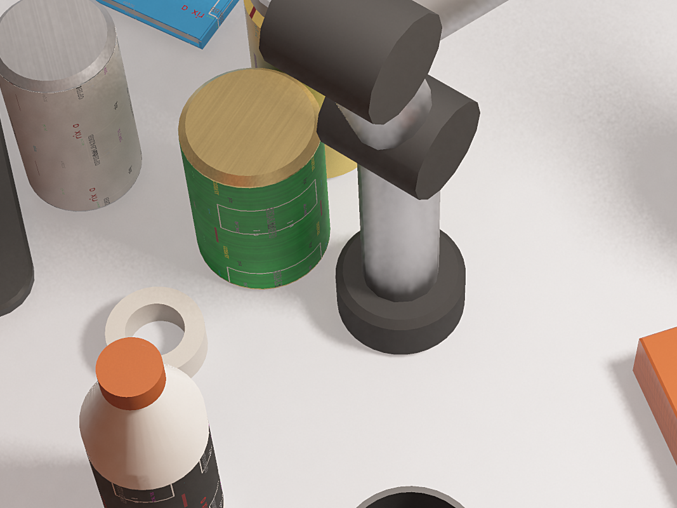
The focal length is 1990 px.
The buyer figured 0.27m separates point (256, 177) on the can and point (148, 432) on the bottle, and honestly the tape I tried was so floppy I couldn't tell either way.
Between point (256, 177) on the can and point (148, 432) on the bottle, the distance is 0.161m.
